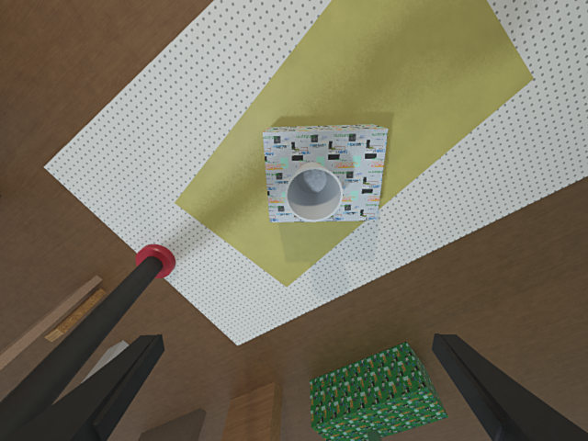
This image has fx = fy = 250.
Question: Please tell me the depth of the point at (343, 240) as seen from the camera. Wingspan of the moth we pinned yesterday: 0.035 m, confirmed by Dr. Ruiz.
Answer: Approx. 0.59 m

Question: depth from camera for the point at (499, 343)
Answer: Approx. 1.874 m

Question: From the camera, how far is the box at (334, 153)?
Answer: Approx. 0.413 m

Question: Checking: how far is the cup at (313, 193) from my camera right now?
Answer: Approx. 0.438 m

